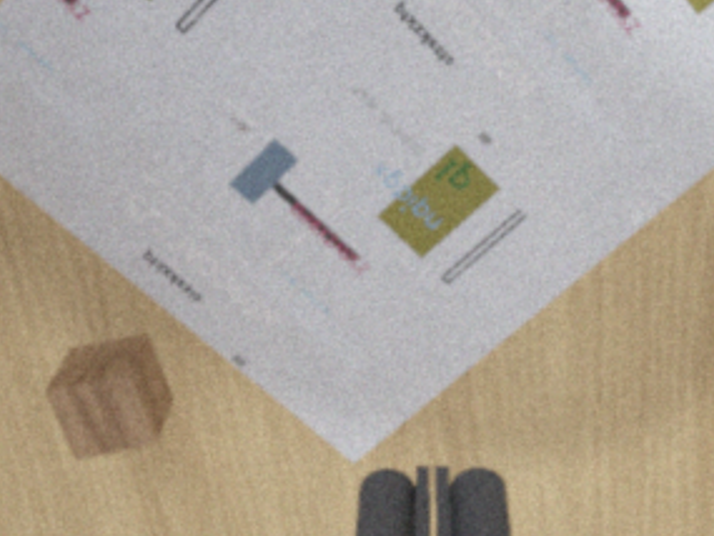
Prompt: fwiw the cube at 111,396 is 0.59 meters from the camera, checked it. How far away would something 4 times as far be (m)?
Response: 2.36 meters

